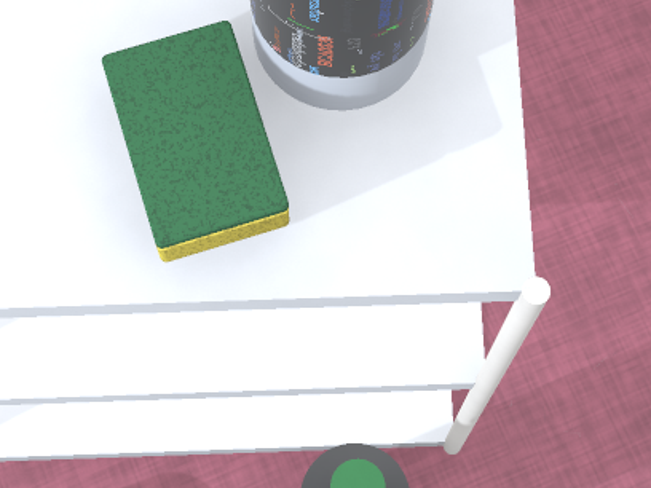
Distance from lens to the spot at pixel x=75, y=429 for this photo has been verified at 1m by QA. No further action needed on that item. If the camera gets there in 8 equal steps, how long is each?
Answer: 0.125m.
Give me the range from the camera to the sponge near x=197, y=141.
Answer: 0.622m.
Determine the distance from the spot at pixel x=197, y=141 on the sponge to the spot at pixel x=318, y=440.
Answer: 0.41m.
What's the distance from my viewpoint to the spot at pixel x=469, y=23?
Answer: 0.663m.
